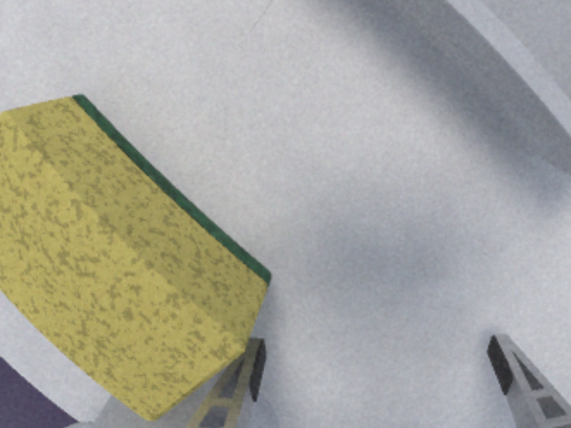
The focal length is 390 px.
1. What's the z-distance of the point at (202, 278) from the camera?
0.105 metres.
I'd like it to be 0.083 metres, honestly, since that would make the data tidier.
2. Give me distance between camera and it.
0.105 metres.
